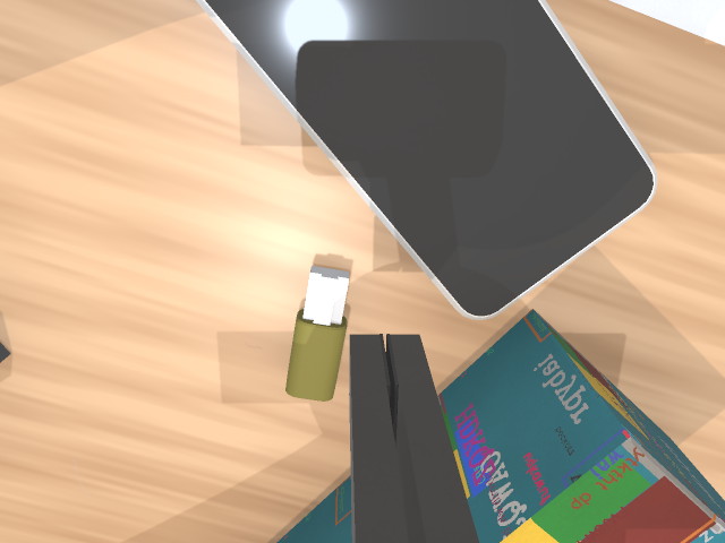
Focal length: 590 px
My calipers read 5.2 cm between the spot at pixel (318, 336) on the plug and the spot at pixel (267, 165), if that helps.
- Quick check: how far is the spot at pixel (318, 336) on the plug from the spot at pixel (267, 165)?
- 5.2 cm.
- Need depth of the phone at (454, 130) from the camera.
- ~16.1 cm.
